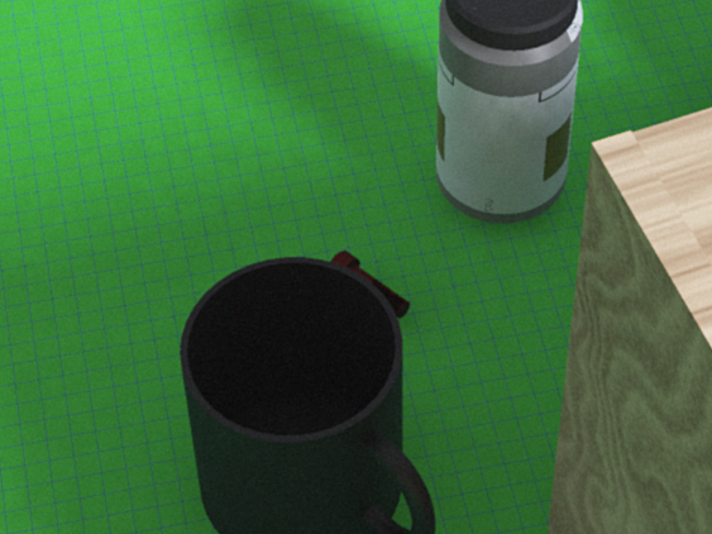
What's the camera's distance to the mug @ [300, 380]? 37.1 in
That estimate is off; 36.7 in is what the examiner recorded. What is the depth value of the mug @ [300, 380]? 36.7 in
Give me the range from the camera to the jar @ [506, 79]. 35.8 in
